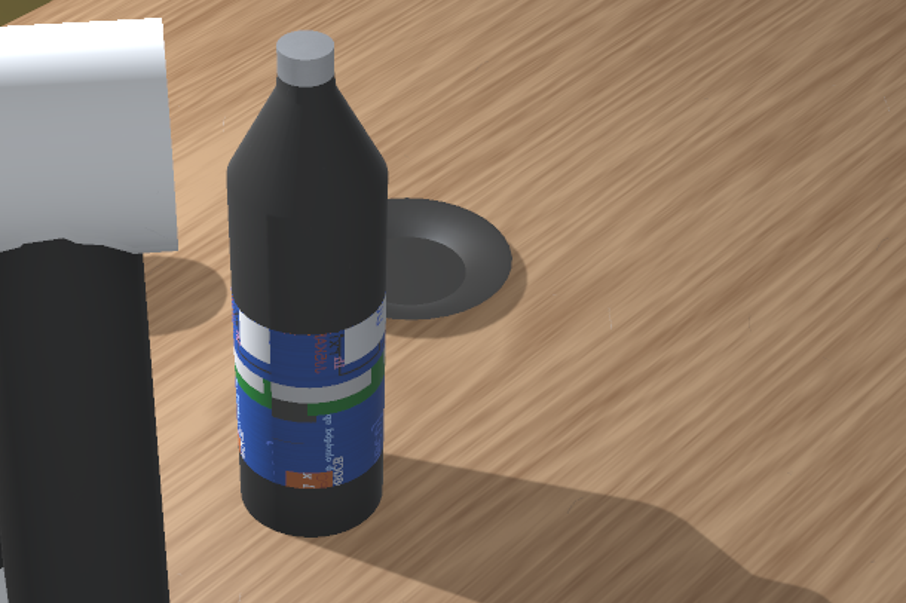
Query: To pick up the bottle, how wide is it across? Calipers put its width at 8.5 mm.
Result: Roughly 8.5 centimetres. The 8.5 mm figure must have the wrong number or unit.
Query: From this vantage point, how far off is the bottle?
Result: 111.8 centimetres
